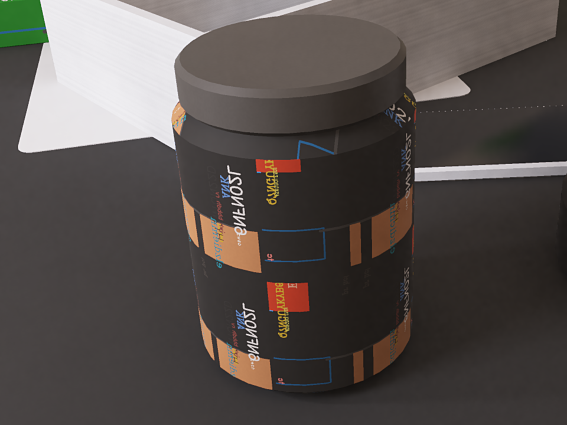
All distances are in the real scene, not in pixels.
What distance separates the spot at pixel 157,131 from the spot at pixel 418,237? 7.2 inches.
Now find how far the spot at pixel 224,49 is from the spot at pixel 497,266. 6.3 inches.
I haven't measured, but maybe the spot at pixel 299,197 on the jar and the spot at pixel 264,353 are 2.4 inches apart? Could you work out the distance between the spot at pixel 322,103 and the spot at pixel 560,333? 5.7 inches.
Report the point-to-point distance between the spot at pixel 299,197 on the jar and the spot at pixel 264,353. 2.5 inches.
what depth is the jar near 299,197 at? 9.7 inches.
